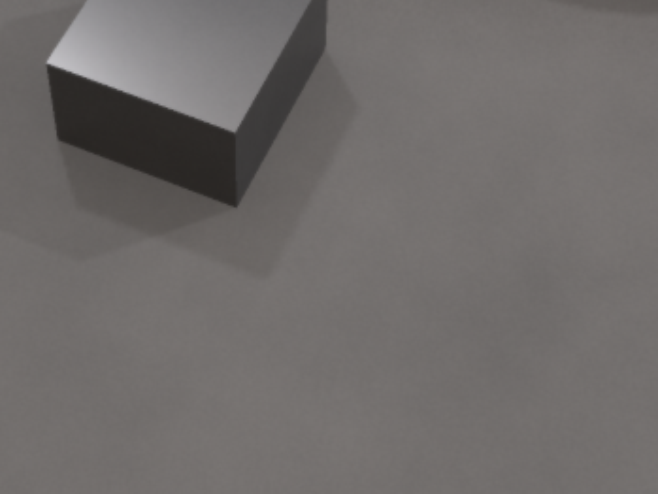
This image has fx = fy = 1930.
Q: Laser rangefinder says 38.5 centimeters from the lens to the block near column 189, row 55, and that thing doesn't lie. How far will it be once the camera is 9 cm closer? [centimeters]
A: 29.5 cm
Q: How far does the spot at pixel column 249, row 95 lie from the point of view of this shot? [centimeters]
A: roughly 38 cm
